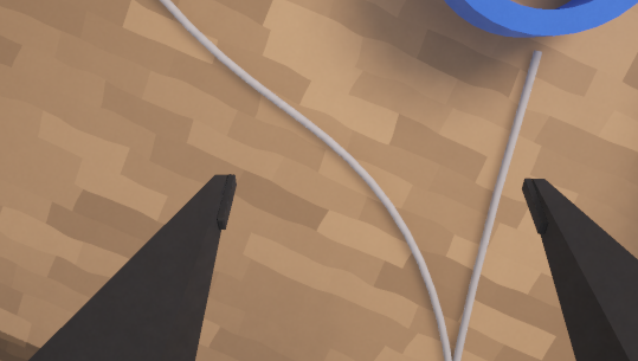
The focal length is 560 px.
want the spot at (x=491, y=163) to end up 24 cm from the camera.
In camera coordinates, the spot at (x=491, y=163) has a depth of 27 cm.
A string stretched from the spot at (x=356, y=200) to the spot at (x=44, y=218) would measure 17 cm.
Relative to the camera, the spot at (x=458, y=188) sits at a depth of 28 cm.
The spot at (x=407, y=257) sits 29 cm from the camera.
